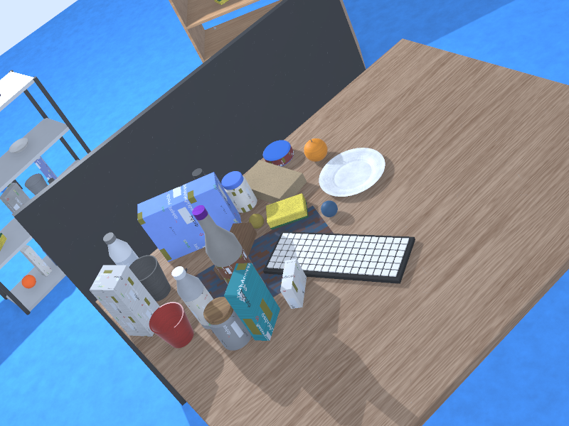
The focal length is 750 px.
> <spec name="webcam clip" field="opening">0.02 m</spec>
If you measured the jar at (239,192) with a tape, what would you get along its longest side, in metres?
About 0.12 m
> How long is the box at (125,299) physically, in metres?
About 0.18 m
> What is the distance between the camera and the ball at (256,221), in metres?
About 1.96 m
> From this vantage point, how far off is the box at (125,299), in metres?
About 1.77 m
